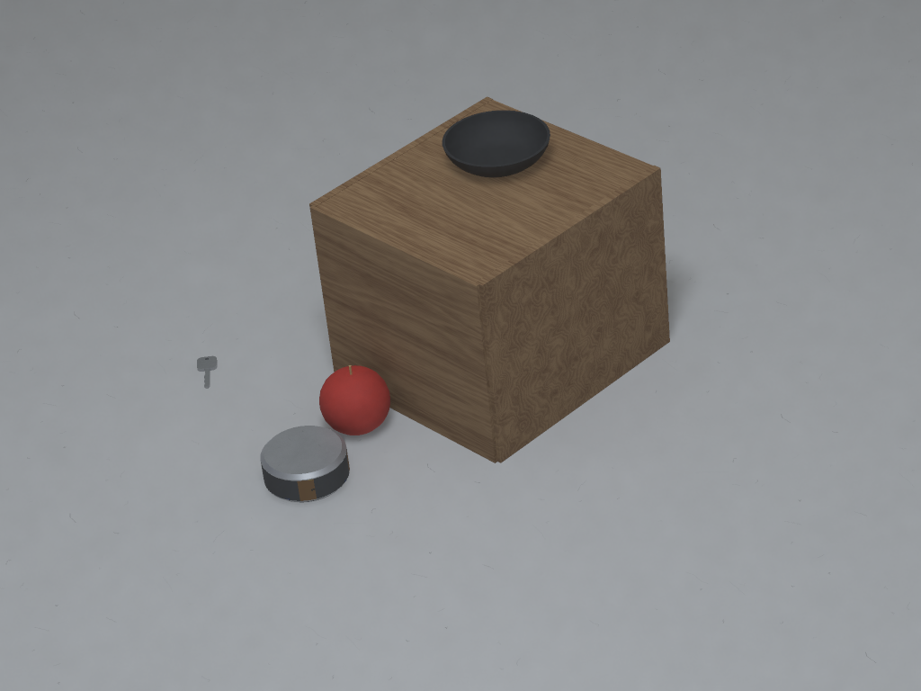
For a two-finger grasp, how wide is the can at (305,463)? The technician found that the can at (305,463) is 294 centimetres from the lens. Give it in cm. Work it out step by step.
Depth ≈ 294.0 cm (from the question)
Endpoints: (263, 470), (347, 456)
Span in pixels = √((347 - 263)² + (470 - 456)²) = 85 px
Focal length ≈ 2590 px
Physical span = depth · span in pixels / focal length = 294.0 · 85 / 2590 = 9.6 cm
